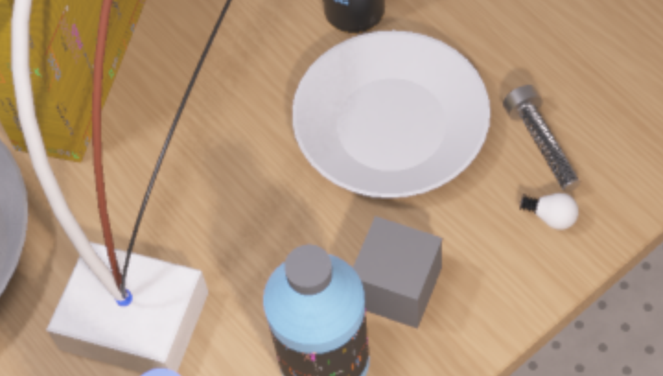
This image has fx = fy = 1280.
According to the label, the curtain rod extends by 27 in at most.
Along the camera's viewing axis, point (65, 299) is 37.2 in out.
